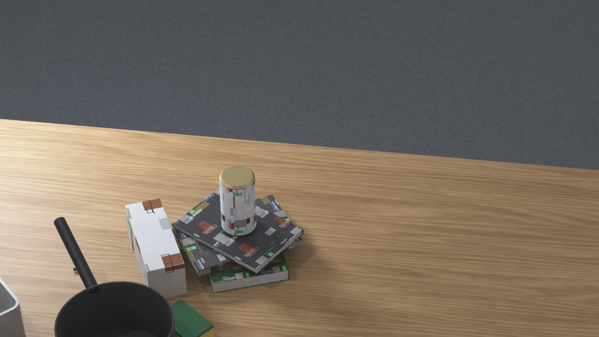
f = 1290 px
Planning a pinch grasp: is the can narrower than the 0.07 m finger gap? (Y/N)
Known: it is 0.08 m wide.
N

